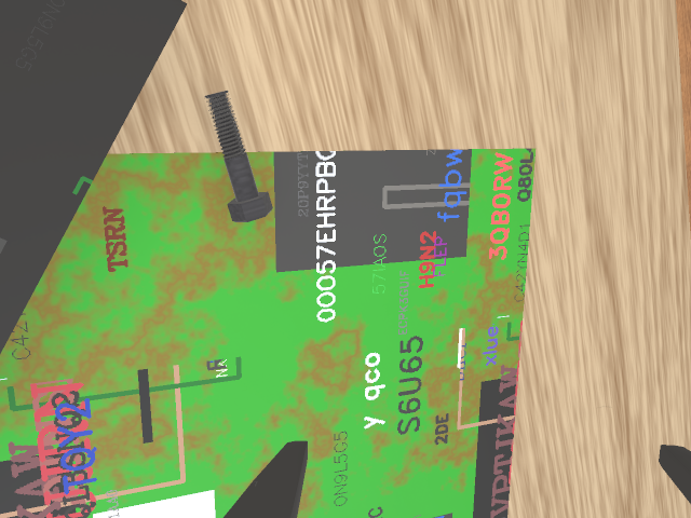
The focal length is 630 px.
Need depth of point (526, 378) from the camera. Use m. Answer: About 0.28 m.
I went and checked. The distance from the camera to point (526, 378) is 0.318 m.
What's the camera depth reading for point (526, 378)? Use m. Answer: 0.318 m.
